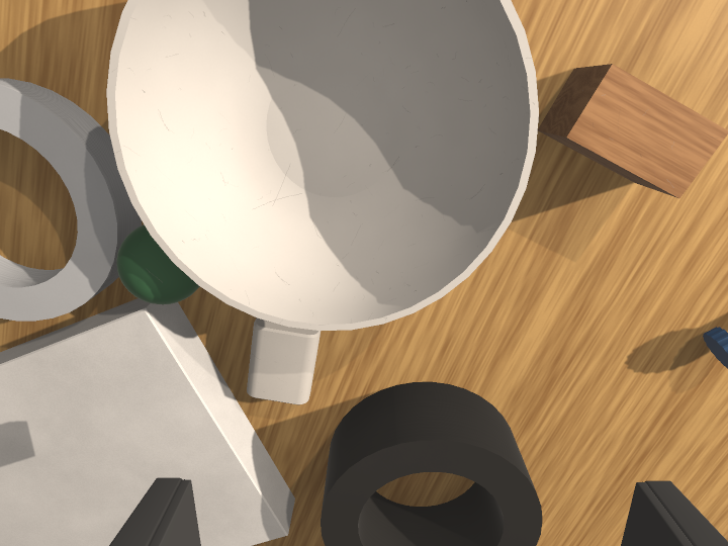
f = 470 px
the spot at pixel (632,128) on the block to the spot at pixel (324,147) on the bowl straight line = 0.13 meters
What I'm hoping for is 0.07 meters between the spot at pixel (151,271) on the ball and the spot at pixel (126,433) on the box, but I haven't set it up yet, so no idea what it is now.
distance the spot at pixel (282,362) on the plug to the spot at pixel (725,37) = 0.25 meters
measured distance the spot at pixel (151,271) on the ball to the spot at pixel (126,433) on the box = 0.1 meters
